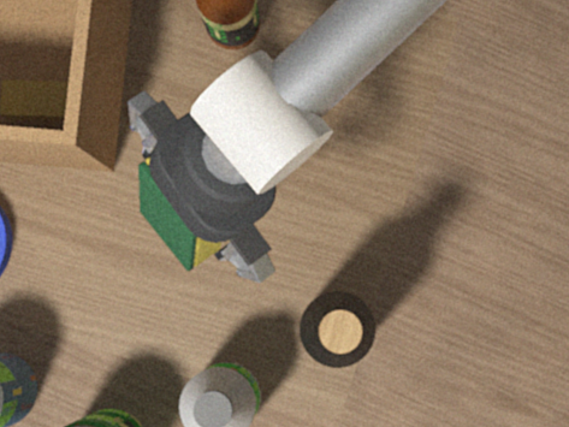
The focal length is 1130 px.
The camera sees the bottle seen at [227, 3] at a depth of 36.1 inches.
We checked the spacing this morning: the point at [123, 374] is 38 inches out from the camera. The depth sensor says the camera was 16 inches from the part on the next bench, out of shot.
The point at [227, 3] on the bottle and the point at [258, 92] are 13.1 inches apart.
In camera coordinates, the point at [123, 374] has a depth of 38 inches.
